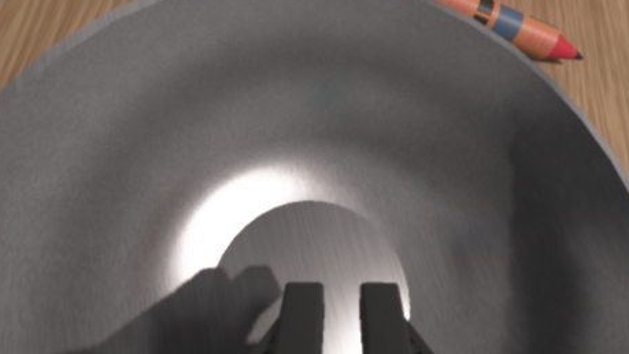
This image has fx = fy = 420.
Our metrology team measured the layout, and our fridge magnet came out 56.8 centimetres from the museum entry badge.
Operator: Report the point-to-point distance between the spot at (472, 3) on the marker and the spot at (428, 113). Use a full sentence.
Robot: A straight line from the spot at (472, 3) on the marker to the spot at (428, 113) would be 8.2 centimetres long.
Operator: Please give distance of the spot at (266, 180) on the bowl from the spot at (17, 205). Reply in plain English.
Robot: Straight-line distance, the spot at (266, 180) on the bowl to the spot at (17, 205): 7.8 centimetres.
